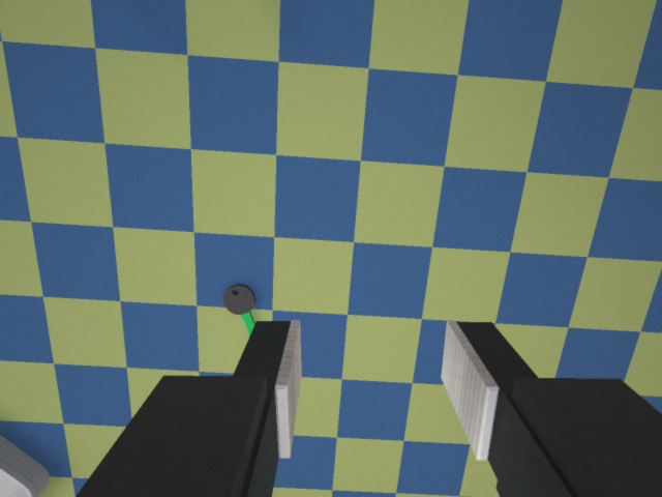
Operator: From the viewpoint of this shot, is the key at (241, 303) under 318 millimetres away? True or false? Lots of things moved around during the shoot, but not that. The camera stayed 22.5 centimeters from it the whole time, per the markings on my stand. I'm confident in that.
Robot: True
